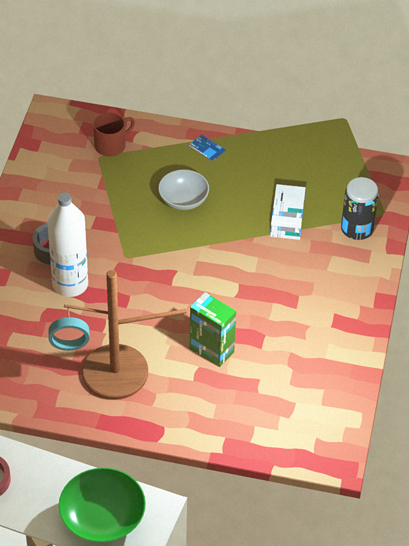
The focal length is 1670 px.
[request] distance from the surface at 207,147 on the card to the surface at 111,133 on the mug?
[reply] around 0.26 m
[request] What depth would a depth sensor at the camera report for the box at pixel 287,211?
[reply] around 4.19 m
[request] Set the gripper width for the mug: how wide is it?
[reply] around 0.09 m
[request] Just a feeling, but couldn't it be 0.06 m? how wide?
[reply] around 0.09 m
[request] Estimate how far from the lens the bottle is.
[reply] around 3.94 m
